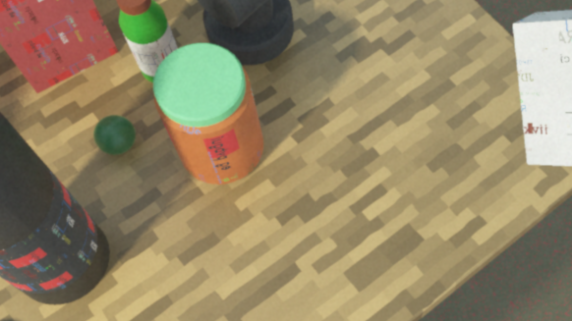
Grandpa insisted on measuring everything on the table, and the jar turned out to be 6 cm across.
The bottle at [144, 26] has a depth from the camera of 55.1 cm.
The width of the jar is 6 cm.
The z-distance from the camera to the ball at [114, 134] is 56.4 cm.
